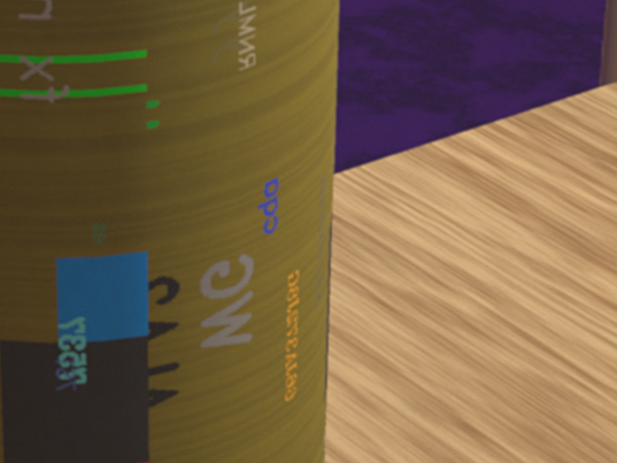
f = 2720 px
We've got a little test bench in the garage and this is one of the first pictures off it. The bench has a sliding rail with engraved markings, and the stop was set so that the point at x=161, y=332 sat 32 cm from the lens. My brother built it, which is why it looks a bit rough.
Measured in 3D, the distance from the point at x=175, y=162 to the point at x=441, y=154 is 18 cm.
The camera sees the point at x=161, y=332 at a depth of 32 cm.
